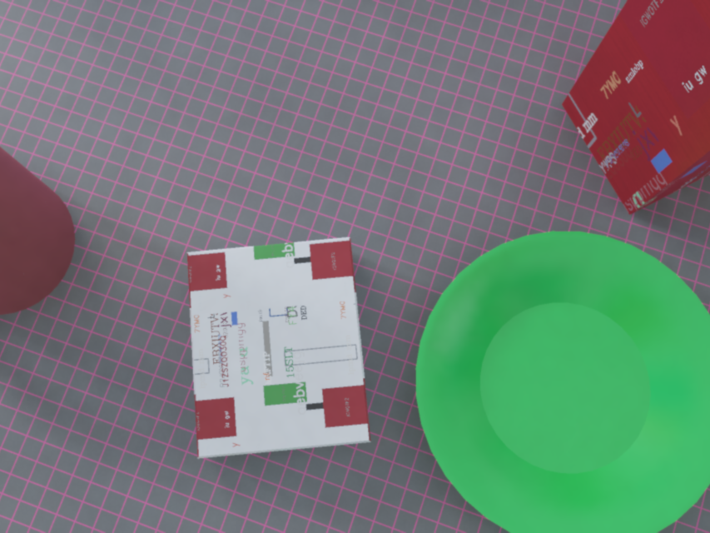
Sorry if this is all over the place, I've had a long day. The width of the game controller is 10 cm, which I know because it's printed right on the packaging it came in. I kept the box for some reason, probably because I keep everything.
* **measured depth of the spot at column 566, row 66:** 41 cm
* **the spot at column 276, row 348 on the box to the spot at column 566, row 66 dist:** 21 cm
